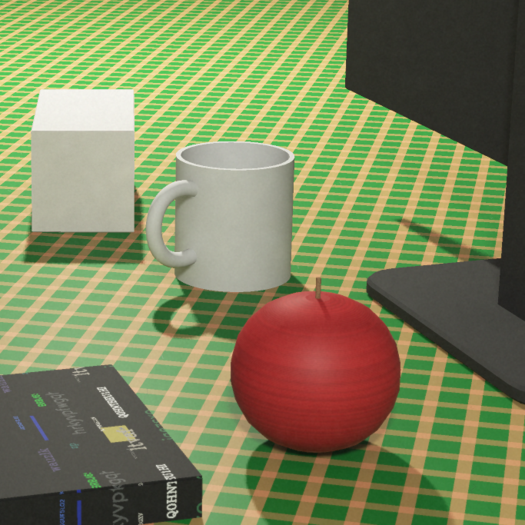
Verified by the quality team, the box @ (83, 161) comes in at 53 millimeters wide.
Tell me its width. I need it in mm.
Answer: 53 millimeters
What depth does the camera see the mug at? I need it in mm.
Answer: 829 millimeters
